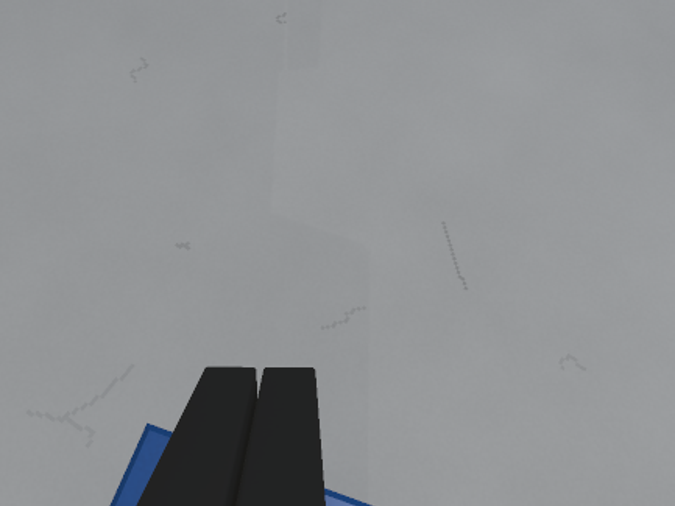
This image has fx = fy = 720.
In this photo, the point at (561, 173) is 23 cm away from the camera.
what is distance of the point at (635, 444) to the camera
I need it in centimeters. 19.5 cm
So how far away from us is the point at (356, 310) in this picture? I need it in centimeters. 20.5 cm
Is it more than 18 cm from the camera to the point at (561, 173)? Yes
